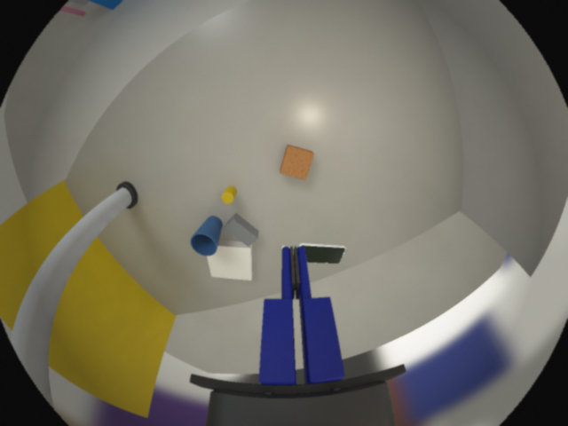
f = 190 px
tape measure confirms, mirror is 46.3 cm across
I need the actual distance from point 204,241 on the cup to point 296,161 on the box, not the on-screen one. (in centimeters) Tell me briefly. They're about 32.2 cm apart.
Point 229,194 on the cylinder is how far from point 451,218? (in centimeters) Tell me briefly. That's roughly 223.8 cm.
